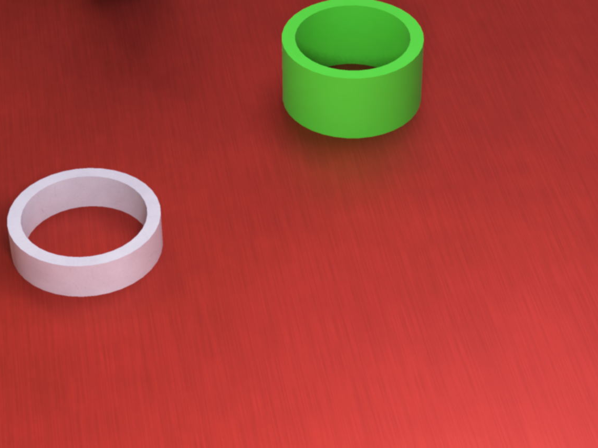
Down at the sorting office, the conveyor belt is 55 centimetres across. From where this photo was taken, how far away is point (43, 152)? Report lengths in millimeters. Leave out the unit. 1171
